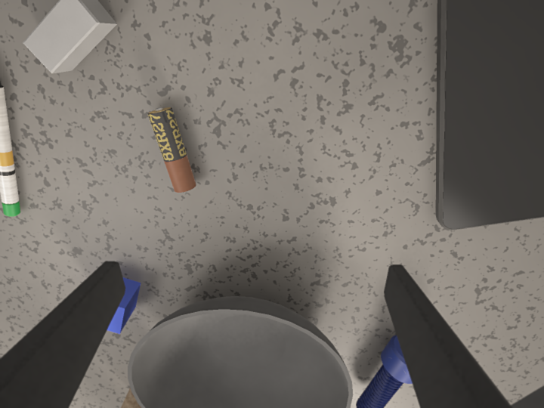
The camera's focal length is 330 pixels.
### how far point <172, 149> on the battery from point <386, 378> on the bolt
roughly 237 mm

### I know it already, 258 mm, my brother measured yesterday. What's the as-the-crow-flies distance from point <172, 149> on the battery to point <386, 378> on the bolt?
258 mm

